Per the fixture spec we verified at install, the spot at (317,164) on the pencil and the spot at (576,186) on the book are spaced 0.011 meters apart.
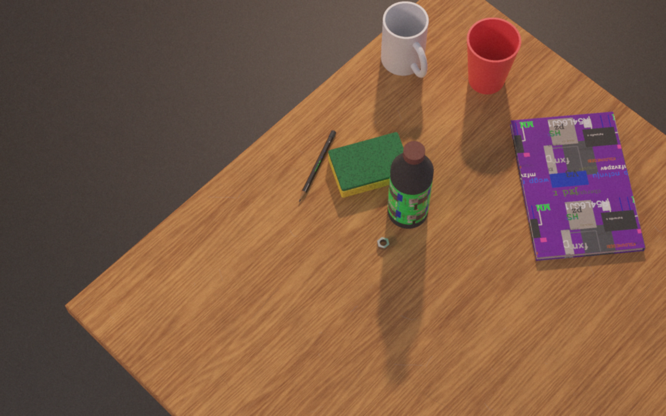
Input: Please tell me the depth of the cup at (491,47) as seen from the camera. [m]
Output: Approximately 1.92 meters.
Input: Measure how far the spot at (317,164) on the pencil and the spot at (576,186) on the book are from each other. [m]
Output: It looks closer to 0.39 meters, so I'd double-check that 0.011 meters.
